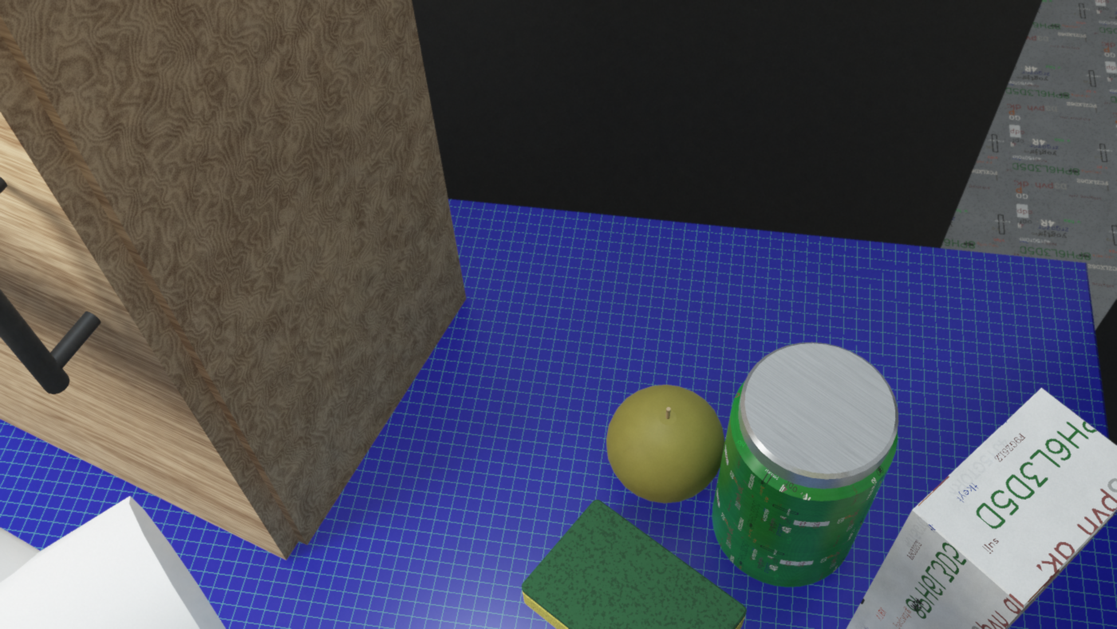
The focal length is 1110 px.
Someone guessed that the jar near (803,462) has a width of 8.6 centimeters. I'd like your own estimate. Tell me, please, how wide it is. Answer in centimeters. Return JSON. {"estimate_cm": 8.1}
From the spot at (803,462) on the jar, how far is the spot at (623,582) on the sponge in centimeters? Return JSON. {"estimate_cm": 15}
